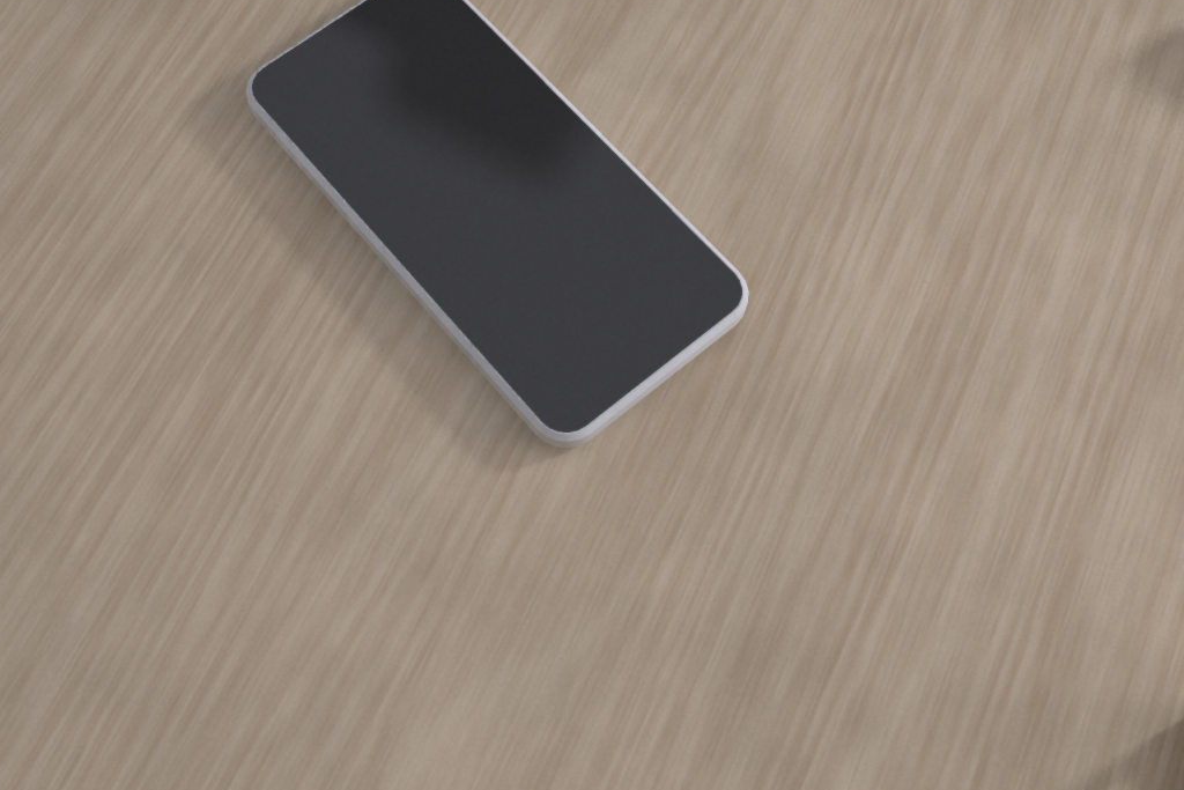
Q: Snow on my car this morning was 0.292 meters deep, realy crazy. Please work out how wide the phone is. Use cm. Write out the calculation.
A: Depth ~ 45.5 cm
Edges: (401, 281), (585, 118)
Span in the image = sqrt((585 - 401)**2 + (281 - 118)**2) = 246 px
Focal length ~ 1550 px
Actual span = depth * span in the image / focal length = 45.5 * 246 / 1550 = 7.2 cm
